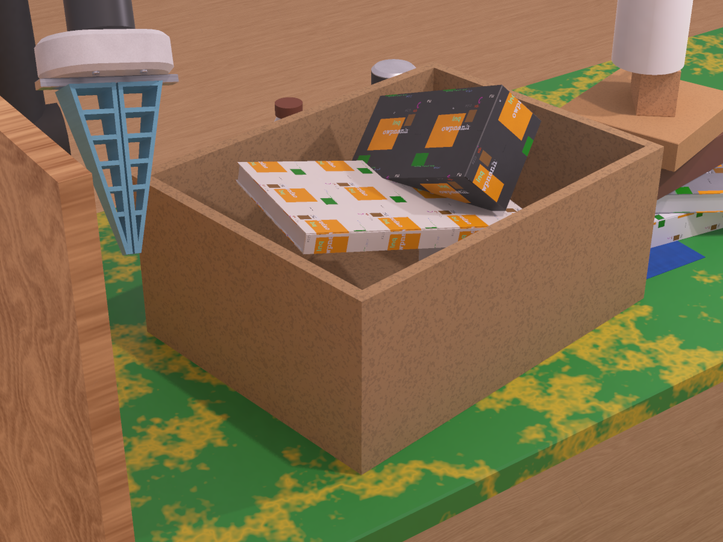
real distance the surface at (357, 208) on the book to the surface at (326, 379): 16.8 centimetres
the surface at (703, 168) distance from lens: 142.1 centimetres
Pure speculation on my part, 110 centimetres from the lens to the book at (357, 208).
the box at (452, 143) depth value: 117.3 centimetres
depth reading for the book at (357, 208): 114.1 centimetres
